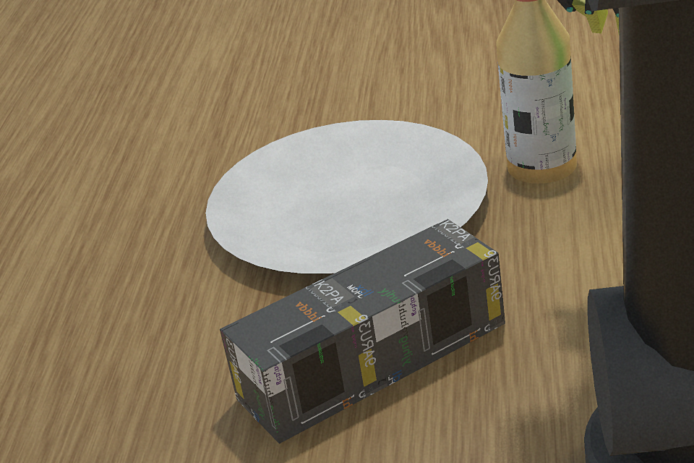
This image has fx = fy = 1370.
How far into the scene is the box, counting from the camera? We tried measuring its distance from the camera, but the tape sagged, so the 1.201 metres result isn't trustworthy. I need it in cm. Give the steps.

True size ≈ 9.4 cm
Endpoints: (341, 270), (394, 381)
Size in pixels = √((394 − 341)² + (381 − 270)²) = 123 px
Depth = focal length × true size / size in pixels = 1370 × 9.4 / 123 = 104.7 cm
